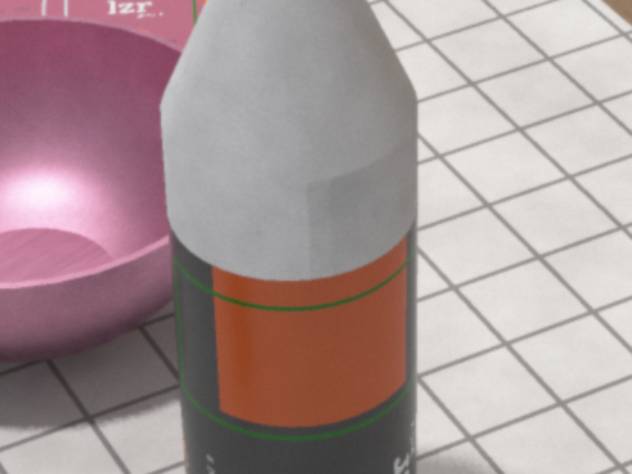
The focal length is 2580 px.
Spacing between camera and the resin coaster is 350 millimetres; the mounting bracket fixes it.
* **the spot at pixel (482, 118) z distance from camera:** 1074 millimetres
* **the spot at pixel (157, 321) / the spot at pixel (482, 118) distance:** 183 millimetres
